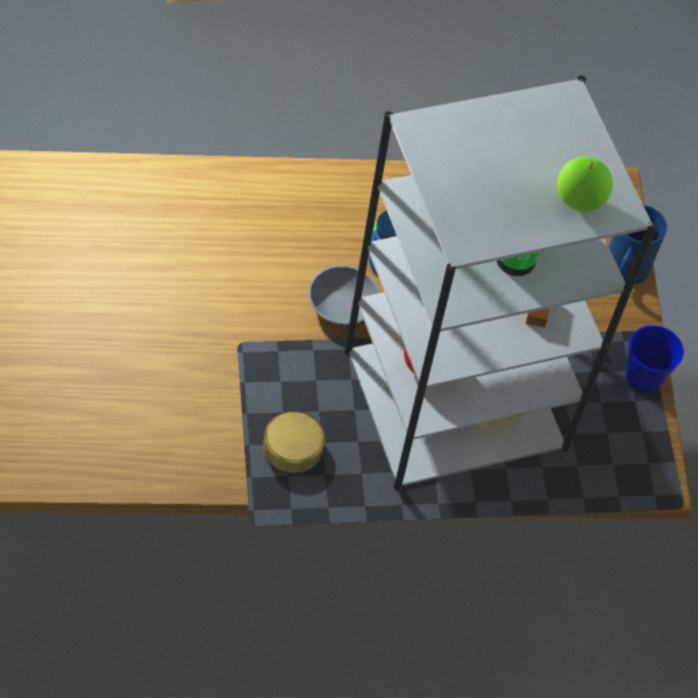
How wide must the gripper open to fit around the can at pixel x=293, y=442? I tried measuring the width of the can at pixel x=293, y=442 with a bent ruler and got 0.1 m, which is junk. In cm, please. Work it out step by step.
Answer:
Distance from the camera ≈ 255.4 cm
Opposite edges: (264, 442), (323, 442)
Apparent size = 323 - 264 = 59 px
Focal length ≈ 1820 px
Physical size = distance from the camera * apparent size / focal length = 255.4 * 59 / 1820 = 8.3 cm
